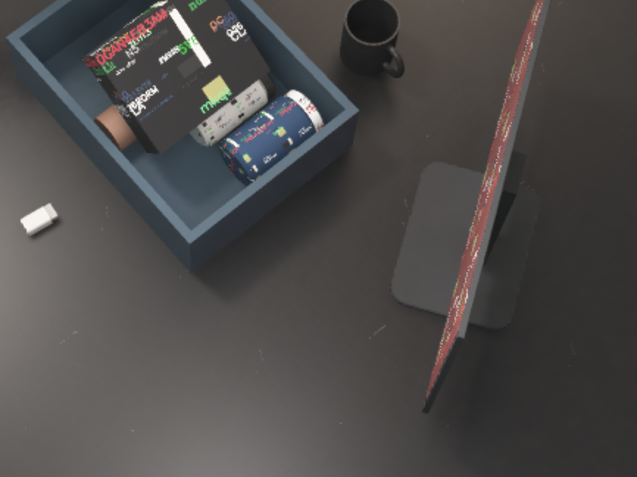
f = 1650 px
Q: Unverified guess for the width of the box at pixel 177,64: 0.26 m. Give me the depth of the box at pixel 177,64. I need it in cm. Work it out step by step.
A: Actual span ≈ 20.5 cm
Endpoints: (118, 108), (238, 20)
Apparent span = √((238 − 118)² + (108 − 20)²) = 149 px
Depth = focal length × actual span / apparent span = 1650 × 20.5 / 149 = 227.0 cm
